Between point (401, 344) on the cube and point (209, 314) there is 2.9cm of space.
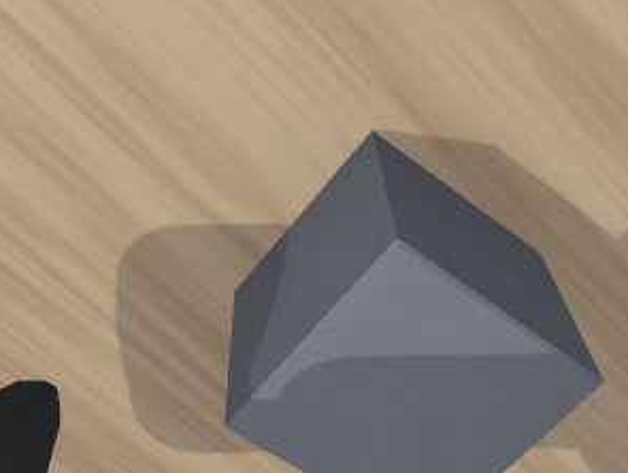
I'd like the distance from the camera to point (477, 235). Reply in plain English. In camera coordinates, point (477, 235) has a depth of 8.3cm.
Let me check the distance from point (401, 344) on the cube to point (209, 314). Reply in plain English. Going straight from point (401, 344) on the cube to point (209, 314) covers 2.9cm.
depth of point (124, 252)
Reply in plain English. The scene depth at point (124, 252) is 9.2cm.
